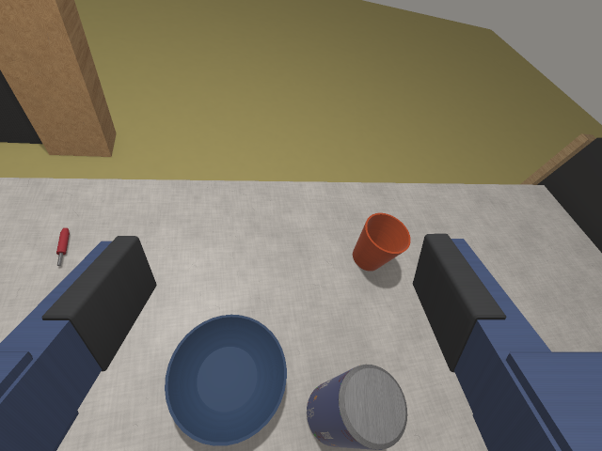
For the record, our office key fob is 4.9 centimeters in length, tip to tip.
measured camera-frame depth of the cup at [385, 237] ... 49.2 centimeters
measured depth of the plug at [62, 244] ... 38.8 centimeters
